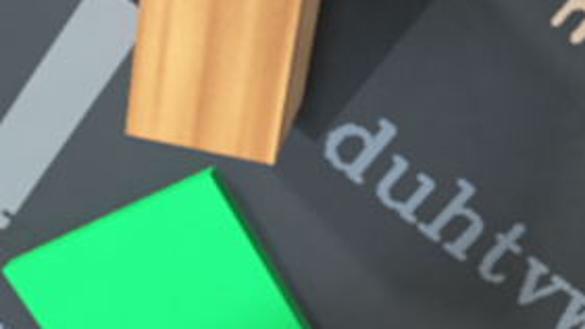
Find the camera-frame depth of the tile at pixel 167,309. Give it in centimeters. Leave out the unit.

16.4

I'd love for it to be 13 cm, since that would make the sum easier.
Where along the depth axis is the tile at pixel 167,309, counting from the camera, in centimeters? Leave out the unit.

16.4

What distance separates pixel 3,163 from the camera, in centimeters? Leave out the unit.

16.2

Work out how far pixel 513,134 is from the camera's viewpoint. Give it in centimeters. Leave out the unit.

14.5

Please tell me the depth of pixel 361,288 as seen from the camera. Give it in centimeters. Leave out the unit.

16.1

